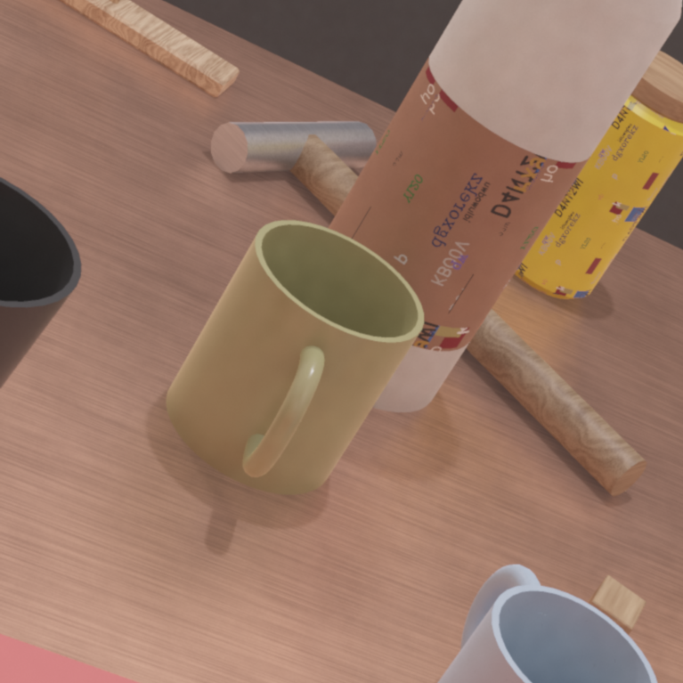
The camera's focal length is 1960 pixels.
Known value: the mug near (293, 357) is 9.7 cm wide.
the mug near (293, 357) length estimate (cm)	14.6
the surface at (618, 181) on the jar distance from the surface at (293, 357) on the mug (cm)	42.4
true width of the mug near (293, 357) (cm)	9.7
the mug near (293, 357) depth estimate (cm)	99.1
